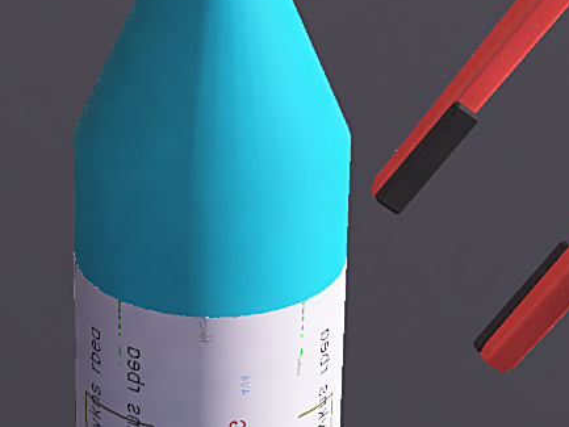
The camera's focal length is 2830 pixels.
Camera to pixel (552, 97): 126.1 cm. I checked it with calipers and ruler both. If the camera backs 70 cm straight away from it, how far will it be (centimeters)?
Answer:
196.1 cm.
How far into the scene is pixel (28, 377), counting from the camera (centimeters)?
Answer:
103 cm.
